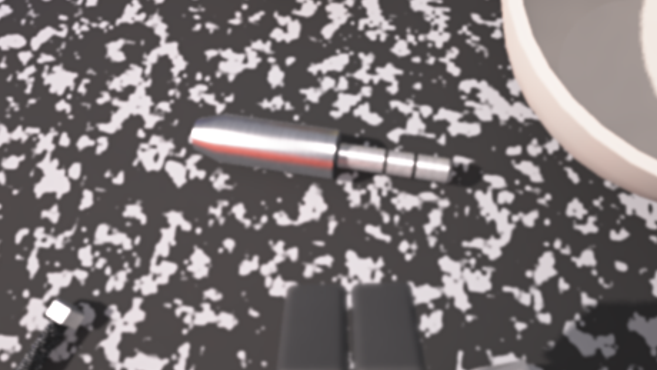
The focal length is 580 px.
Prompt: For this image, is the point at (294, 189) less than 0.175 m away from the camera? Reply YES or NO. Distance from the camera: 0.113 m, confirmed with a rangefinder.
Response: YES

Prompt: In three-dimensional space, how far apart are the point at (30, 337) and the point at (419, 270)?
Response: 0.071 m

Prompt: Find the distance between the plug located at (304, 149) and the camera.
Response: 0.106 m

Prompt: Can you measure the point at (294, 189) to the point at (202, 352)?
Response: 0.034 m

